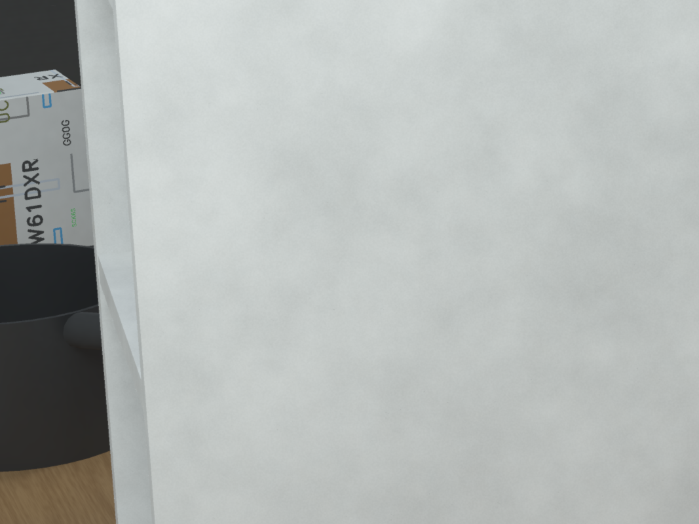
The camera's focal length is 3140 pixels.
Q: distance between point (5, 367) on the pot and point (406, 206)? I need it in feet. I'd say 1.8 feet.
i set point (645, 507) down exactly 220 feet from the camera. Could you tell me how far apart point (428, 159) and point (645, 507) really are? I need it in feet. Estimated: 0.7 feet.
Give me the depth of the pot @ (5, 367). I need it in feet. About 6.2 feet.
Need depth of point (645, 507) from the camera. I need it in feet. About 4.8 feet, going by the photo. Is 220 feet a typo?
